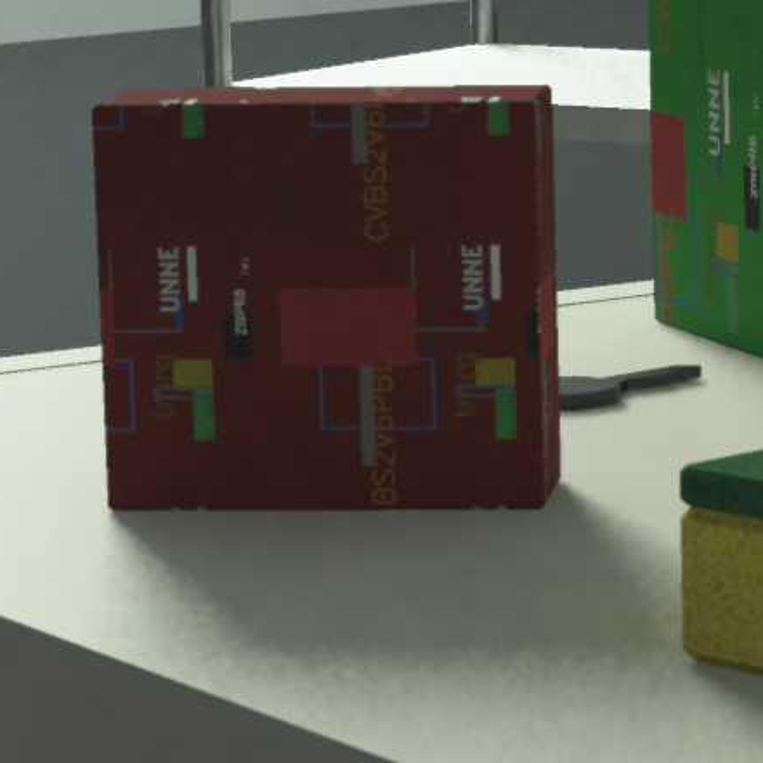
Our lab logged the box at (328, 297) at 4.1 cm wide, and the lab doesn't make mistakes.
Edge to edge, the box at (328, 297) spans 4.1 cm.
